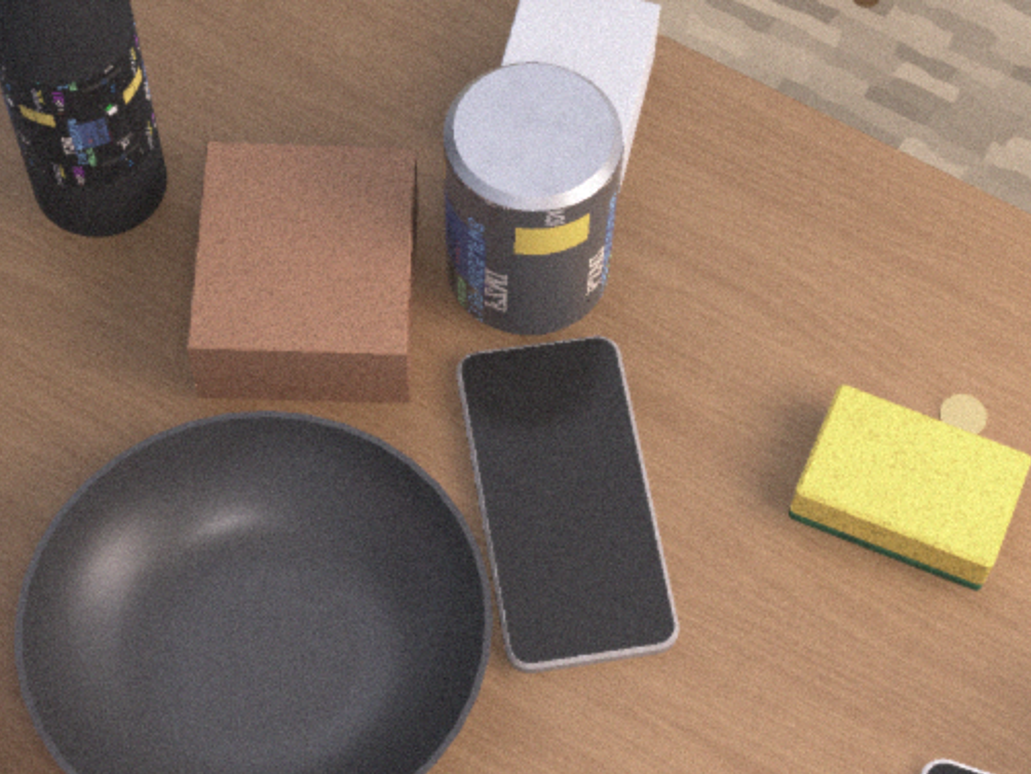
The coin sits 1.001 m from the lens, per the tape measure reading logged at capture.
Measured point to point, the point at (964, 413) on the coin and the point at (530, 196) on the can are 0.227 m apart.
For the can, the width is 0.071 m.
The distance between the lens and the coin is 1.001 m.
